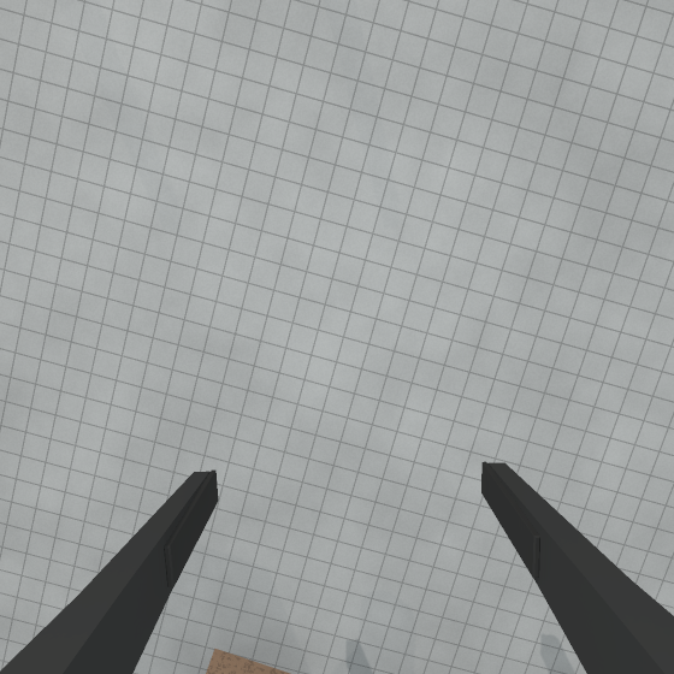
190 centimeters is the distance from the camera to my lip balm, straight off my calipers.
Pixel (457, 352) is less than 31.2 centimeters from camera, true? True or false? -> true
